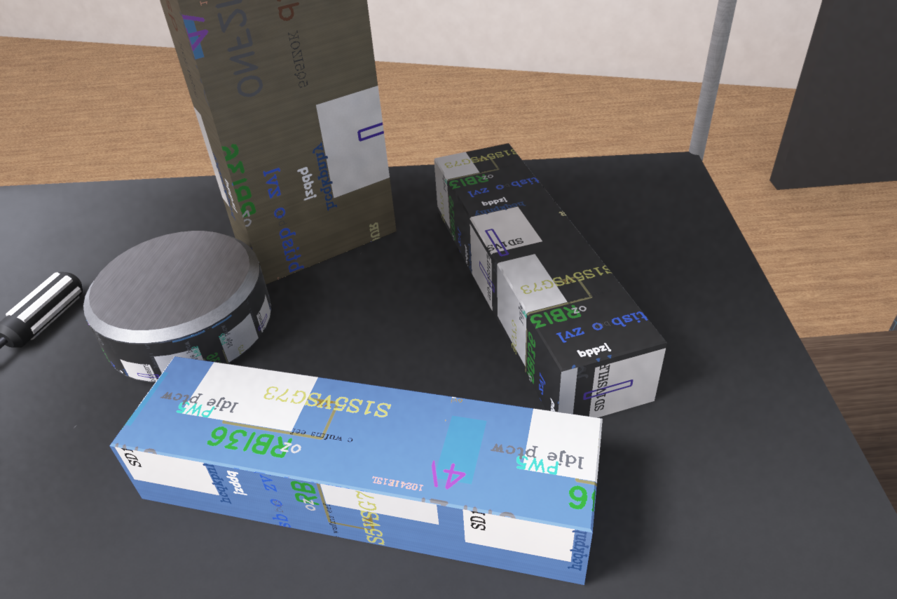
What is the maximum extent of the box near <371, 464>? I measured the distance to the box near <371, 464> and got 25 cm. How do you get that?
Depth = 25.0 cm (your figure)
Edge pixels: (123, 426), (594, 502)
Apparent size = sqrt((594 - 123)**2 + (502 - 426)**2) = 477 px
Focal length ~ 690 px
Physical size = depth * apparent size / focal length = 25.0 * 477 / 690 = 17.3 cm
